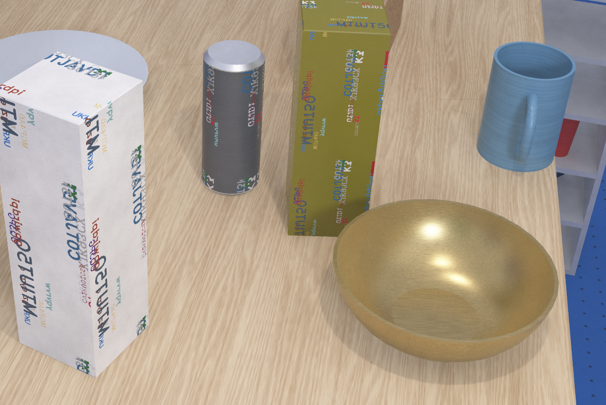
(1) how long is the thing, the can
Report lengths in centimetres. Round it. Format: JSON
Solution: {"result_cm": 14}
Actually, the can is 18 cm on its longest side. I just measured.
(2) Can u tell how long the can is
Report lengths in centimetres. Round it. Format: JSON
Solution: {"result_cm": 18}
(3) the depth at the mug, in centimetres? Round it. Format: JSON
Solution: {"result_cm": 127}
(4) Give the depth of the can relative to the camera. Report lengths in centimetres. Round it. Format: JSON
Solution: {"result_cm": 117}
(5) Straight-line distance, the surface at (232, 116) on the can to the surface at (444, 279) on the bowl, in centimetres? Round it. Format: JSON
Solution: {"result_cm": 29}
